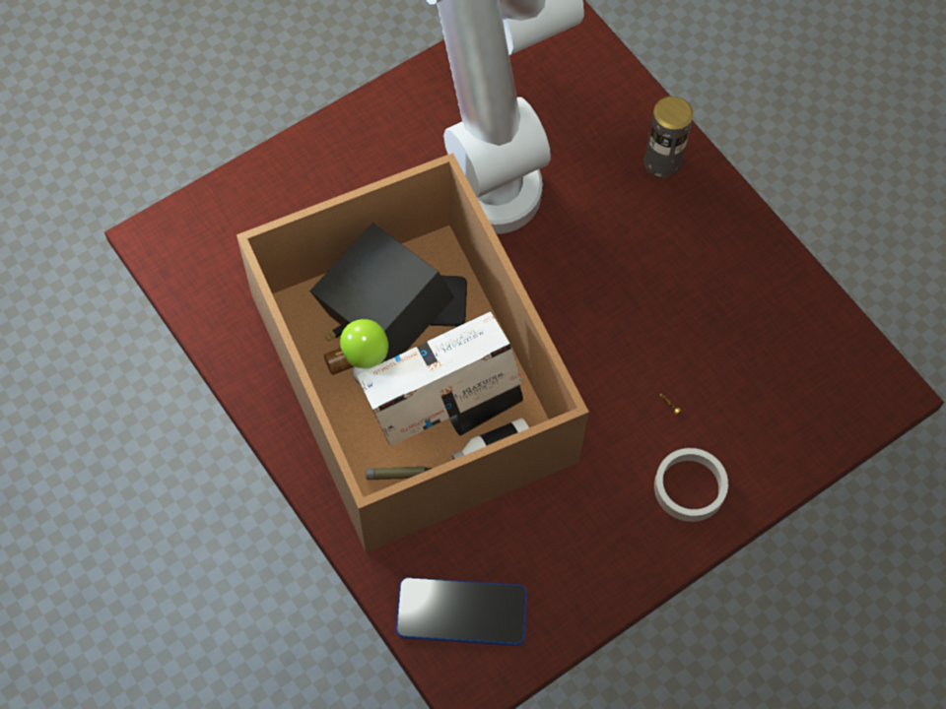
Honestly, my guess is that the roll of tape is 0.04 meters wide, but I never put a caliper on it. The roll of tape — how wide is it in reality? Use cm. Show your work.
Depth ≈ 202.6 cm
Opposite edges: (656, 473), (725, 496)
Size in pixels = √((725 − 656)² + (496 − 473)²) = 73 px
Focal length ≈ 1590 px
True size = depth × size in pixels / focal length = 202.6 × 73 / 1590 = 9.3 cm
